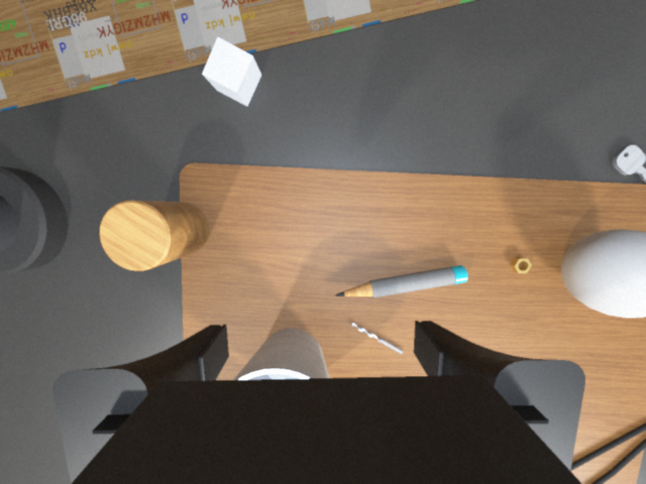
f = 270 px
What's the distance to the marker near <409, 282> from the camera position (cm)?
22.6

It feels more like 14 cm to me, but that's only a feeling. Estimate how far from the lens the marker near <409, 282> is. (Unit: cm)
22.6

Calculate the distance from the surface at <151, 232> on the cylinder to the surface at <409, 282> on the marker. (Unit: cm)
19.6

